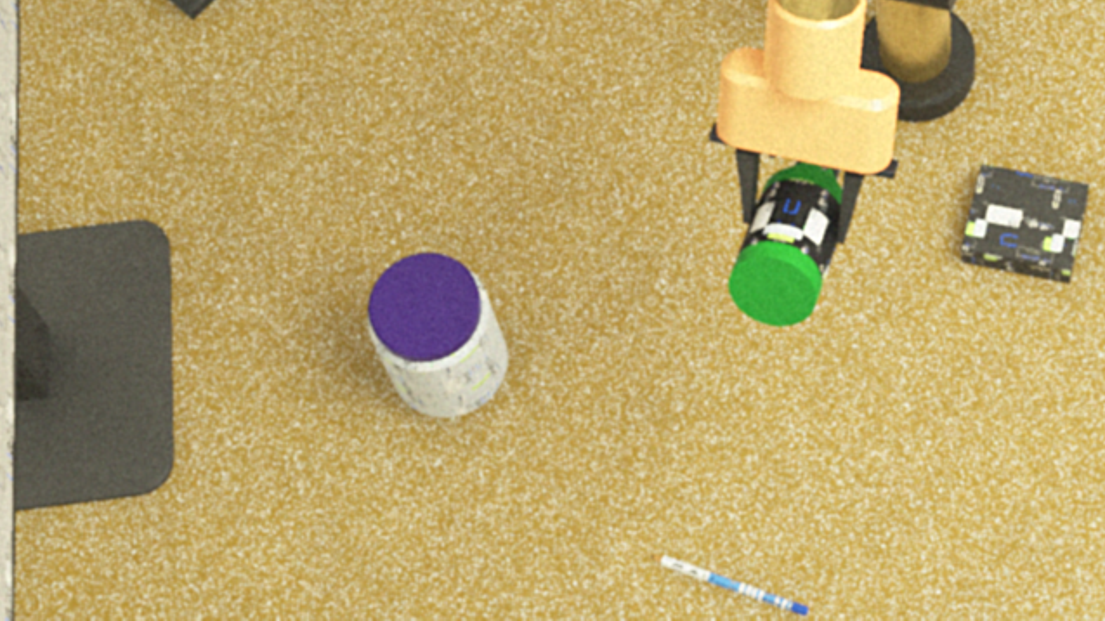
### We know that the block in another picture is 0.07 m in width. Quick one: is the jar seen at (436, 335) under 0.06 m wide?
no

